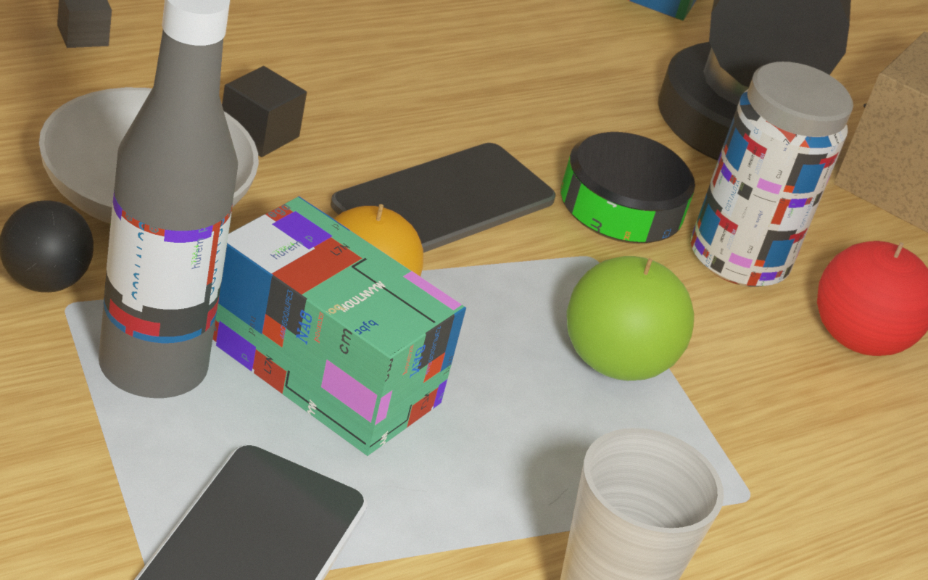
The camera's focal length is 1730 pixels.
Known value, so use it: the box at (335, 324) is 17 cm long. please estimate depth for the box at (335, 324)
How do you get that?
True span ≈ 17.0 cm (from the question)
Edge pixels: (225, 254), (442, 398)
Span in pixels = √((442 − 225)² + (398 − 254)²) = 260 px
Distance = focal length × true span ÷ span in pixels = 1730 × 17.0 ÷ 260 = 113.1 cm
